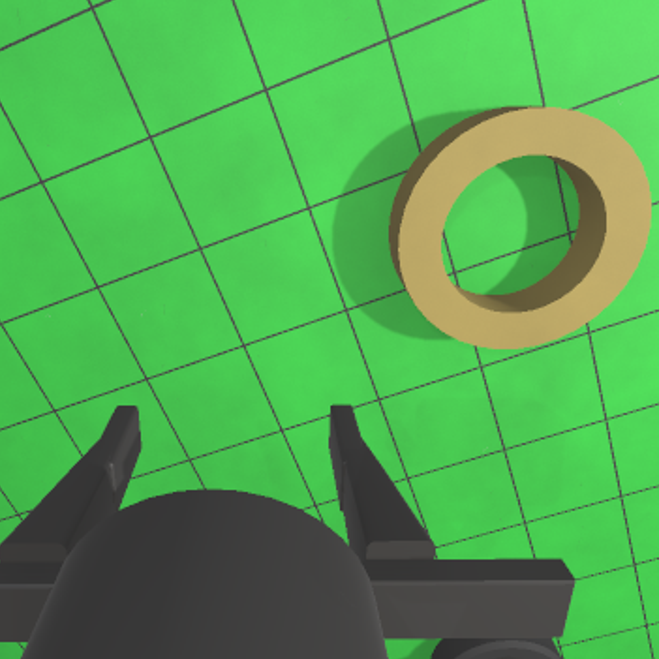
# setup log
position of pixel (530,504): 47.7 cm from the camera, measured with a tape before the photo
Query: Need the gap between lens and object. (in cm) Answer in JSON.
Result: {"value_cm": 47.7}
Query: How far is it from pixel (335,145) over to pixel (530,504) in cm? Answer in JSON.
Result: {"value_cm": 33.7}
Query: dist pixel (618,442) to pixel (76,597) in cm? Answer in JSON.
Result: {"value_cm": 45}
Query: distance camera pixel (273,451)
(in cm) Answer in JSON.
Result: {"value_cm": 43.3}
